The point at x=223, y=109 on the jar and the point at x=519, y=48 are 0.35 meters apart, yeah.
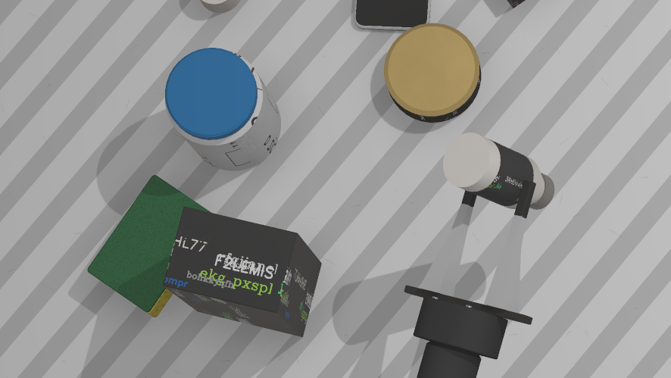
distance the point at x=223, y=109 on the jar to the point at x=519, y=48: 0.35 meters
